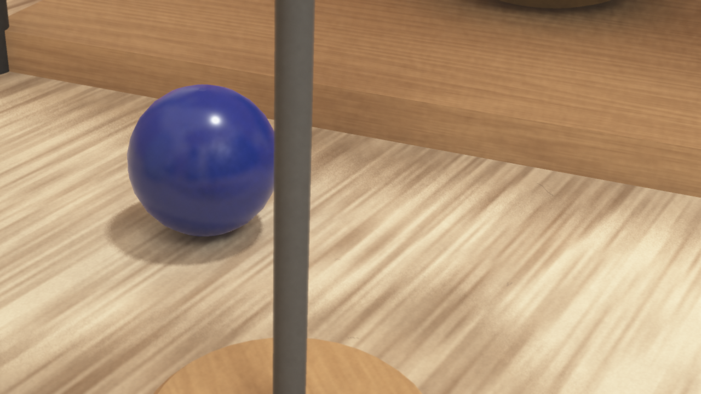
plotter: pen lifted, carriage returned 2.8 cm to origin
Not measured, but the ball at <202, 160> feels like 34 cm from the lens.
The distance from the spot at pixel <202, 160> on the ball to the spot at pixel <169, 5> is 16.7 cm.
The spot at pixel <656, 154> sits 31.9 cm from the camera.
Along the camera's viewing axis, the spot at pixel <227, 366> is 22.4 cm out.
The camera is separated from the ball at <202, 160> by 26.4 cm.
